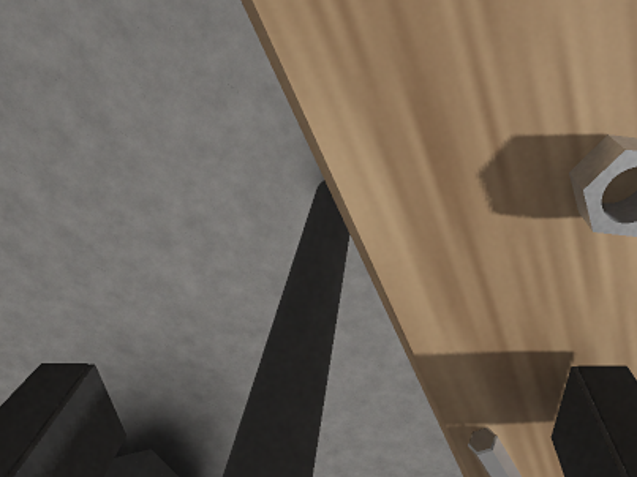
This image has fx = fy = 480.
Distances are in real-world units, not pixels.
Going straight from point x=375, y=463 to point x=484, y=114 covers 1.682 m.
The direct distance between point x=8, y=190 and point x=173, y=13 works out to 0.581 m.
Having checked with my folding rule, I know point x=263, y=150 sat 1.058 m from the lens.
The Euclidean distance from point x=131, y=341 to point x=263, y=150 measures 0.702 m.
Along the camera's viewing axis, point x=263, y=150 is 1.058 m out.
